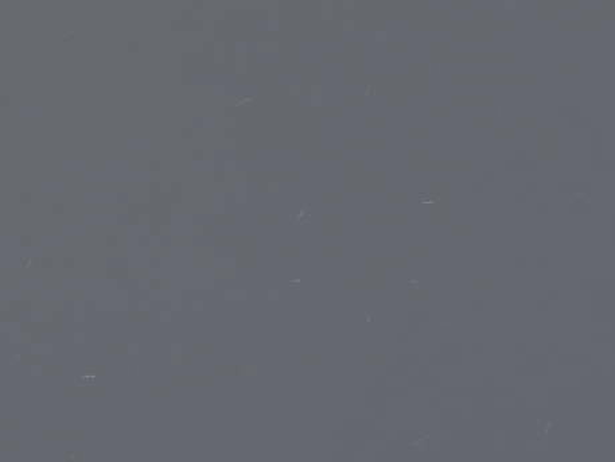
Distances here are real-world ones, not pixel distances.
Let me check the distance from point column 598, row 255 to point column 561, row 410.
As the crow flies, point column 598, row 255 to point column 561, row 410 is 24 millimeters.

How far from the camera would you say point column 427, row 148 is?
The camera sees point column 427, row 148 at a depth of 495 millimeters.

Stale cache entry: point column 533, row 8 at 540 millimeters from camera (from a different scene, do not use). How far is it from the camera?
Relative to the camera, point column 533, row 8 sits at a depth of 500 millimeters.

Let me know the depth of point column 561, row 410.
Along the camera's viewing axis, point column 561, row 410 is 490 millimeters out.

